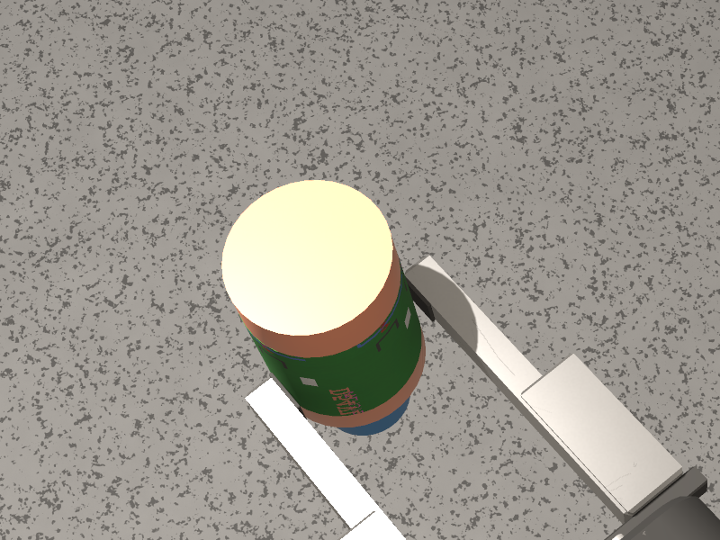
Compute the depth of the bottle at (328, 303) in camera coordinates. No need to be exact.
I'd estimate 45 centimeters.
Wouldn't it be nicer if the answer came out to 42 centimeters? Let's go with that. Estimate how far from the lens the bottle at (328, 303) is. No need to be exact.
Approximately 45 centimeters.
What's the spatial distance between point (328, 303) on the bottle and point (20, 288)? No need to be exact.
Straight line: 117 centimeters.
